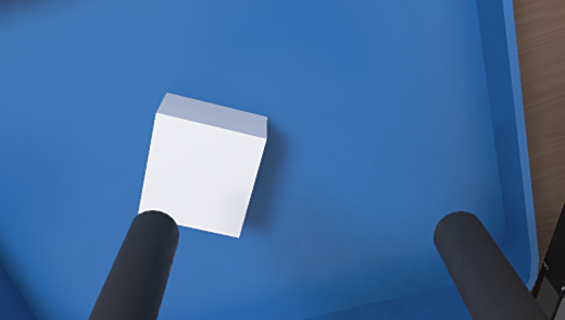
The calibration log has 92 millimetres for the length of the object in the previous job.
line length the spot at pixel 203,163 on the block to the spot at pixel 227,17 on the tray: 49 millimetres.
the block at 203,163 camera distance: 186 millimetres.
